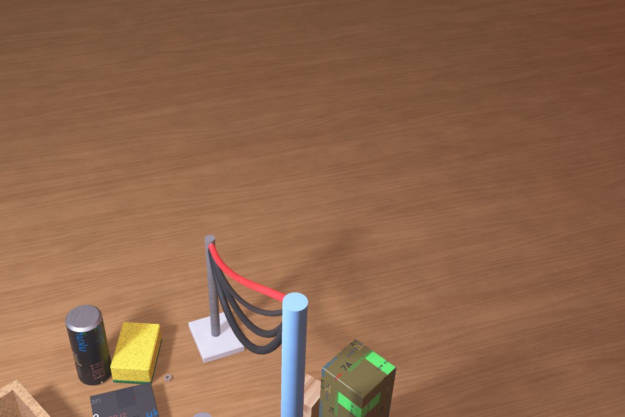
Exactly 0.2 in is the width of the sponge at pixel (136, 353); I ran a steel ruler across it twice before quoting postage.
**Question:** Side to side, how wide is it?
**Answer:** I think there's been a mix-up: it looks like 0.2 feet, not 0.2 in.

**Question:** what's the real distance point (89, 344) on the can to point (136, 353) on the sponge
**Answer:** 0.3 feet

